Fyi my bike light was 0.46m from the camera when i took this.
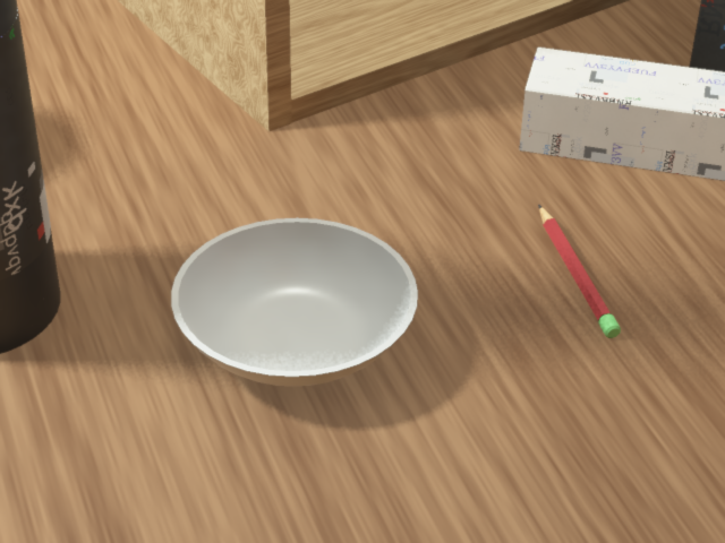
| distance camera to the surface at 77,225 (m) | 0.72 |
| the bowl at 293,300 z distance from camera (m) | 0.67 |
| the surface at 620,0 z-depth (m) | 0.91 |
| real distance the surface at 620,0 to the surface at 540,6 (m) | 0.06 |
